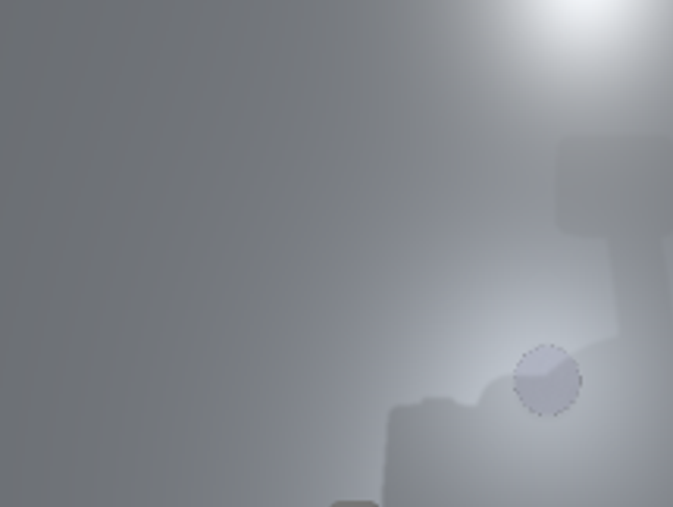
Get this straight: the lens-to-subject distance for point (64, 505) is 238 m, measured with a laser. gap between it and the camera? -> 238 m can't be right. It looks like about 238 mm.
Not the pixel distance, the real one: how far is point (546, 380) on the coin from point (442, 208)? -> 67 mm.
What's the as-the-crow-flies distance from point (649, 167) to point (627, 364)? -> 67 mm.
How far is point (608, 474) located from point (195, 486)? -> 127 mm.
